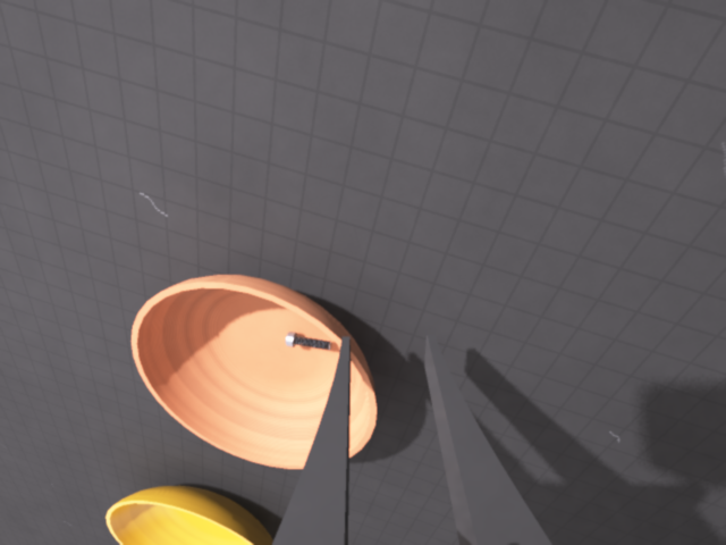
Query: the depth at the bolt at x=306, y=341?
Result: 21 centimeters
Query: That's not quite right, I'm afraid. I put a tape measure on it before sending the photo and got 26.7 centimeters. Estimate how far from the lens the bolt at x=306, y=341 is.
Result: 26.7 centimeters
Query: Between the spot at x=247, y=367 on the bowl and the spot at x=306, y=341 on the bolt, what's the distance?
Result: 7 centimeters
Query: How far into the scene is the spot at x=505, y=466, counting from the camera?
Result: 31.1 centimeters
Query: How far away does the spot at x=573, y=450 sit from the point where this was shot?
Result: 28.6 centimeters
